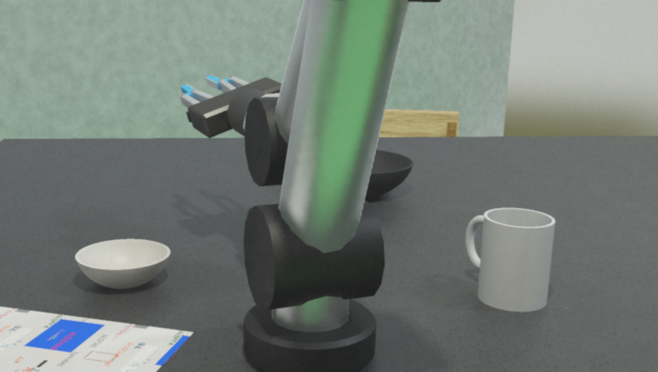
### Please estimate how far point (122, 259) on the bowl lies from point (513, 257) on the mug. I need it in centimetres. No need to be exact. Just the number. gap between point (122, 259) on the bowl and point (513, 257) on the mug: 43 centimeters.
43

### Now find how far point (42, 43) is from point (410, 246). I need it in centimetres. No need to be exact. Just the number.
290

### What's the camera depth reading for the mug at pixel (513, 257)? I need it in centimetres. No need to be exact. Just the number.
80

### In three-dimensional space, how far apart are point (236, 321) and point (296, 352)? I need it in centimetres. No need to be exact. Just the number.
14

